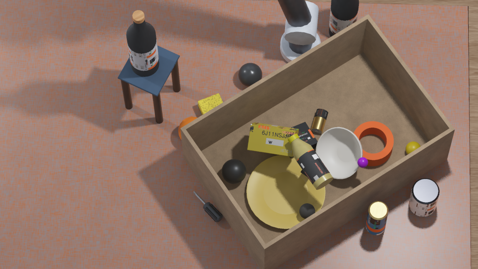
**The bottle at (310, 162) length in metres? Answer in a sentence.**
It's 0.16 m long.

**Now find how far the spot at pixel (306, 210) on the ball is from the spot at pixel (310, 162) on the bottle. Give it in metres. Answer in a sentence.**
It comes to 0.15 m.

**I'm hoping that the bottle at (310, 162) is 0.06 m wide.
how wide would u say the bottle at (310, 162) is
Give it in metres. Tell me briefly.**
Probably around 0.05 m.

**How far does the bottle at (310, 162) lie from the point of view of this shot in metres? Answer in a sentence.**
The depth is 5.01 m.

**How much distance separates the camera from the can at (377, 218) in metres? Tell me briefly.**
Roughly 5 m from the viewpoint.

